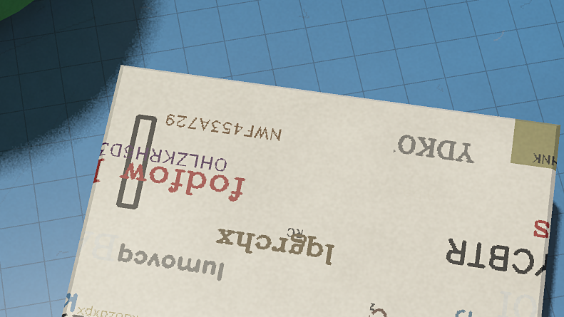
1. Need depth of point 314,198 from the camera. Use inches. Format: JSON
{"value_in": 12.9}
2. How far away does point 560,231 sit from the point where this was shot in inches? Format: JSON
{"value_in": 13.9}
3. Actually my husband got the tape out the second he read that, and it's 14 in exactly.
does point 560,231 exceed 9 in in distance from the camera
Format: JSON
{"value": true}
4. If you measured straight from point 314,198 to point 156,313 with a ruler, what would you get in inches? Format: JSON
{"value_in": 1.4}
